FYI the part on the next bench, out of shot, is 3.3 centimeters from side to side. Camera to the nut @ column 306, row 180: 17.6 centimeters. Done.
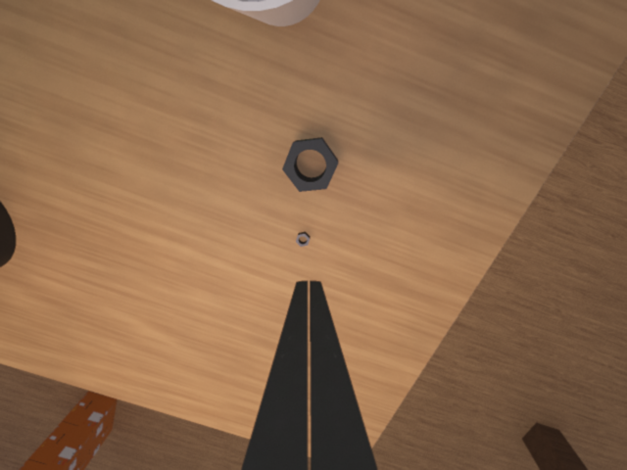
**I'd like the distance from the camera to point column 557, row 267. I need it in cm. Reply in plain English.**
The camera is separated from point column 557, row 267 by 86.5 centimeters.

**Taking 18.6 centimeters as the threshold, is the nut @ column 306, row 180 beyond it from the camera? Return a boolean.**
false

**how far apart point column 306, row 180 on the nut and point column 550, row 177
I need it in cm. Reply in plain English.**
Straight-line distance, point column 306, row 180 on the nut to point column 550, row 177: 85.5 centimeters.

